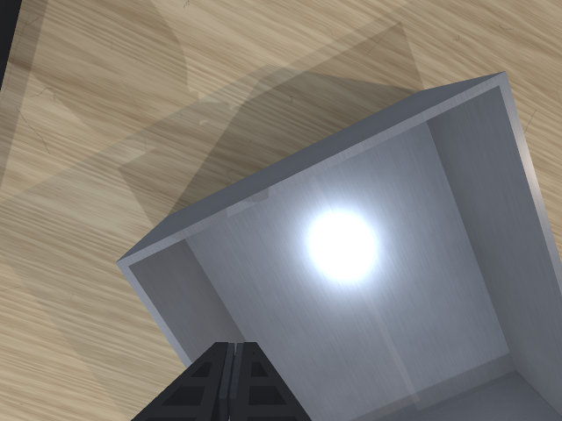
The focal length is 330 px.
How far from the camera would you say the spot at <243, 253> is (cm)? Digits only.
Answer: 25.7
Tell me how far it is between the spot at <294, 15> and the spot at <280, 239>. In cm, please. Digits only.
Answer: 15.5
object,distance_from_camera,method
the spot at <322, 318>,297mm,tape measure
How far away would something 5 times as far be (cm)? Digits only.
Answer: 148.5
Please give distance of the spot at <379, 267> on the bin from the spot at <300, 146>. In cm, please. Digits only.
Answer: 12.4
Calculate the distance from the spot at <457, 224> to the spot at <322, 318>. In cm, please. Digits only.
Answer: 14
